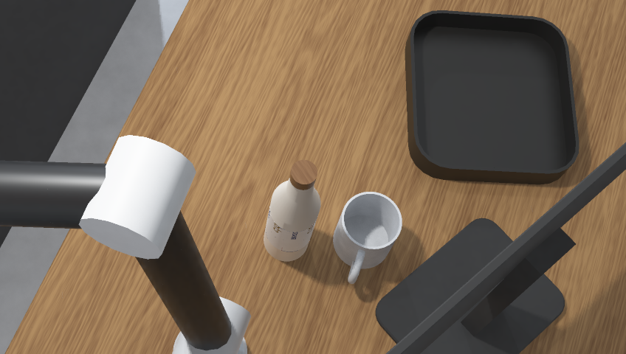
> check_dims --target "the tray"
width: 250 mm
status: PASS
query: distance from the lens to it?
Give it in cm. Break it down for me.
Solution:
Real size = 25.0 cm (given)
Edge pixels: (407, 97), (573, 97)
Size in pixels = 573 - 407 = 166 px
Focal length ~ 970 px
Distance from the camera = focal length * real size / size in pixels = 970 * 25.0 / 166 = 146.1 cm
